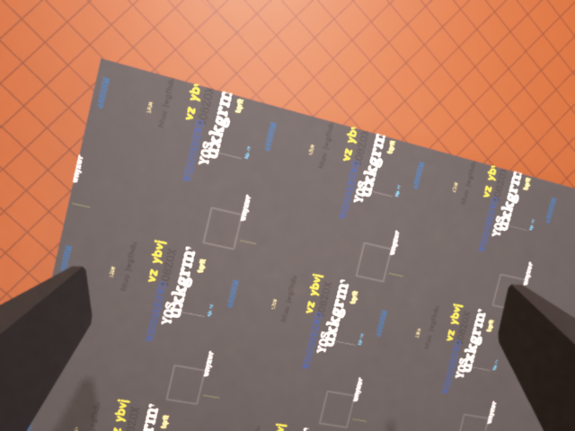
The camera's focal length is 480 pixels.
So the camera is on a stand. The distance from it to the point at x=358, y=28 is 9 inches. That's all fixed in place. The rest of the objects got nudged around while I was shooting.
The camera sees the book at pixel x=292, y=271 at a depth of 8.4 inches.
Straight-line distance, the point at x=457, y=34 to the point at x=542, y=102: 2.2 inches.
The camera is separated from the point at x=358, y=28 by 9 inches.
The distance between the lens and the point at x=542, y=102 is 9.7 inches.
